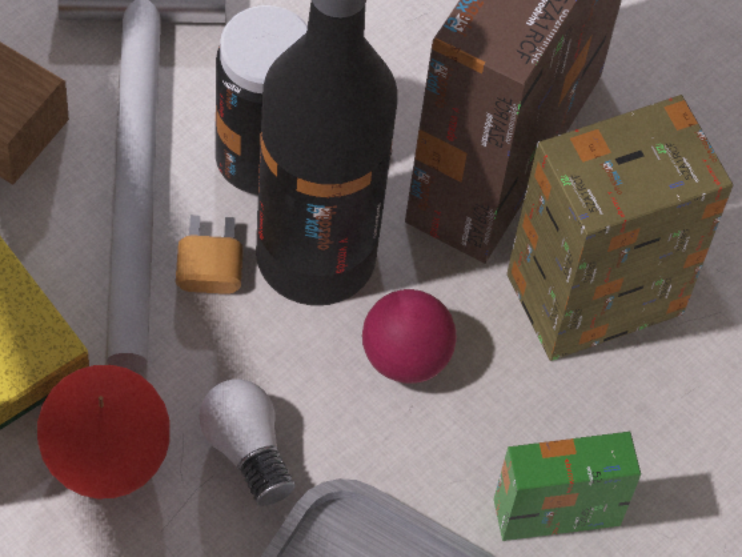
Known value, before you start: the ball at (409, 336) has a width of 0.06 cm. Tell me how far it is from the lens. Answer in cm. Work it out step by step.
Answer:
0.06 cm can't be right, so I'll go by the picture.
Actual span: about 5.5 cm
Edge pixels: (363, 336), (456, 336)
Apparent span = 456 - 363 = 93 px
Focal length: about 2360 px
Depth = focal length * actual span / apparent span = 2360 * 5.5 / 93 = 139.6 cm
